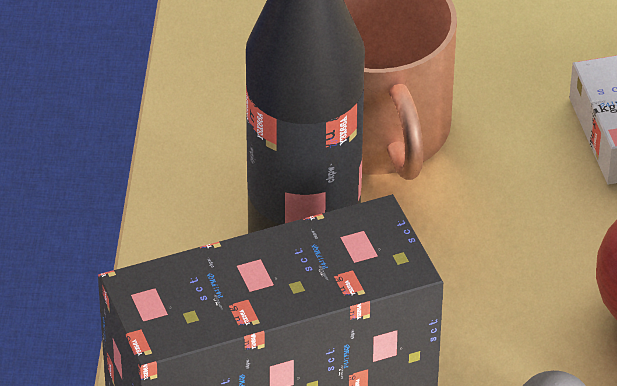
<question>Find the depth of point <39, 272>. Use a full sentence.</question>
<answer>Measured from the camera, point <39, 272> is 7.8 ft away.</answer>
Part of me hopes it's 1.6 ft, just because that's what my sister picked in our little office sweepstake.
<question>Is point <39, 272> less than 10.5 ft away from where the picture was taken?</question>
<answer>Yes</answer>
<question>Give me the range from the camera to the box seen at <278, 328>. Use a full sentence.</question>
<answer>Measured from the camera, the box seen at <278, 328> is 4.5 ft away.</answer>
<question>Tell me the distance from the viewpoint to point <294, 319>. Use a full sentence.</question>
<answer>Point <294, 319> has a depth from the camera of 4.5 ft.</answer>
